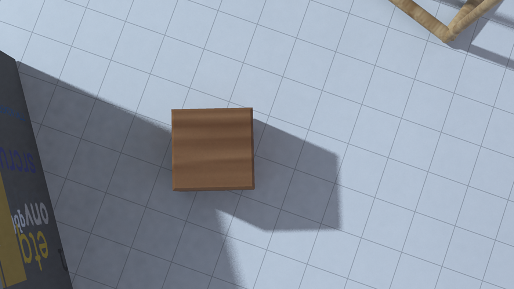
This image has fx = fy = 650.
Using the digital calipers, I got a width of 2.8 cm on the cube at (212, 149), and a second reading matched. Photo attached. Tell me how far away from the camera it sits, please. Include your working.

True size ≈ 2.8 cm, as given
Edges: (172, 150), (253, 148)
Apparent size = √((253 − 172)² + (150 − 148)²) = 81 px
Depth = focal length × true size / apparent size = 650 × 2.8 / 81 = 22.5 cm
